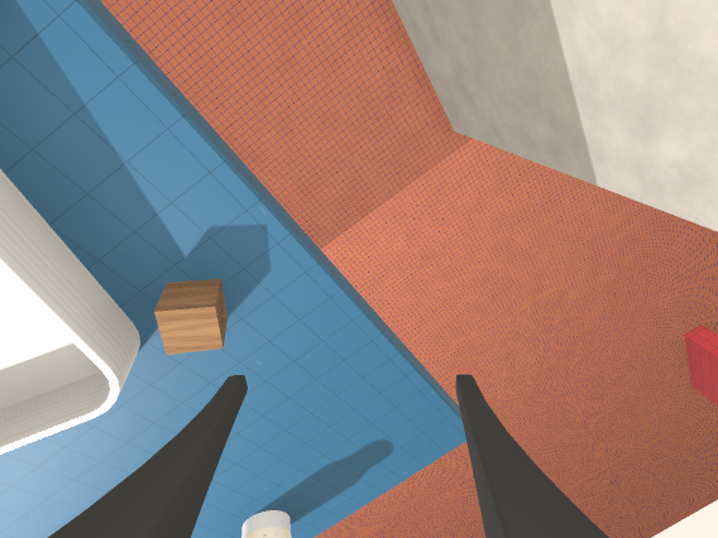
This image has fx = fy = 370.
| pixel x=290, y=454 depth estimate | 324 mm. |
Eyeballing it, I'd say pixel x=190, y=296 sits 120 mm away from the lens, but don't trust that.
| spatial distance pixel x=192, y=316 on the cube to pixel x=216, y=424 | 138 mm. |
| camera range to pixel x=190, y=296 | 212 mm. |
